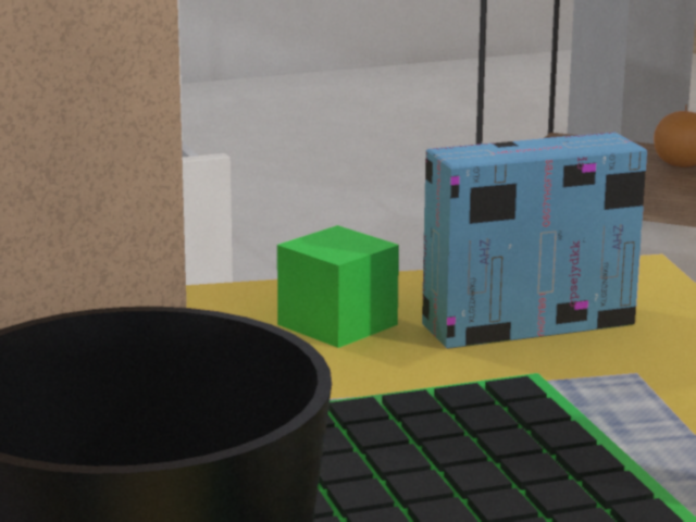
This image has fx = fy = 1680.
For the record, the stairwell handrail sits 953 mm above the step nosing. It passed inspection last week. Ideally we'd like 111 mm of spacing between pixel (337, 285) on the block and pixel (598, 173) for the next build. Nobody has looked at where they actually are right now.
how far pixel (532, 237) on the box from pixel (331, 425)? 140 mm
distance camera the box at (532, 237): 647 mm
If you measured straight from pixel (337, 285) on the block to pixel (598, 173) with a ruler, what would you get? 110 mm
